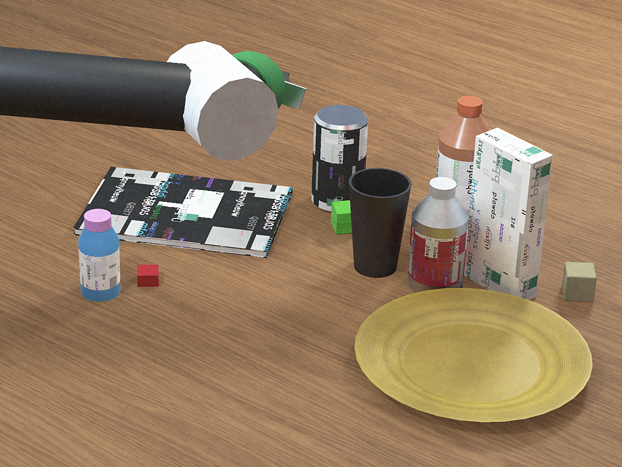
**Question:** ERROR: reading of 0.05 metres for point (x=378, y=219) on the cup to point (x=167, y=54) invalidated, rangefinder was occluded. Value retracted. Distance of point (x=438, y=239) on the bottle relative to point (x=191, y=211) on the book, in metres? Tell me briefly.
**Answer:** roughly 0.34 metres

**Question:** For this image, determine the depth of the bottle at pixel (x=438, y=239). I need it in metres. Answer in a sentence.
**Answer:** That's 1.87 metres.

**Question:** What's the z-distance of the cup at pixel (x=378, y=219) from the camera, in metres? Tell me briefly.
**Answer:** 1.89 metres, roughly.

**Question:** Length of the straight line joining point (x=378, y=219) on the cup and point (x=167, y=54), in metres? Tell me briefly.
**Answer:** ~0.69 metres

